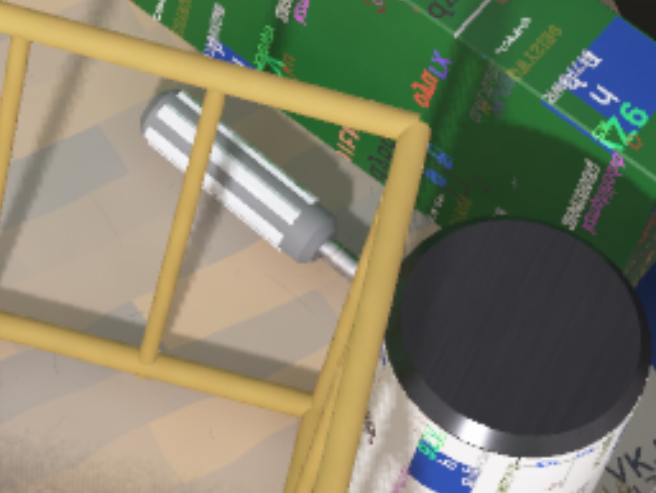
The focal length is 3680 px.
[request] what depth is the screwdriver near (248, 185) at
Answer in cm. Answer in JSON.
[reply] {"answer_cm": 110.1}
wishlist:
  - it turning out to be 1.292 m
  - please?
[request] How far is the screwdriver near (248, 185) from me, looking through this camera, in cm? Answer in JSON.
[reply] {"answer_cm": 110.1}
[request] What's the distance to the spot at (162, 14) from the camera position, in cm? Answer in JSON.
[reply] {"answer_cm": 114.2}
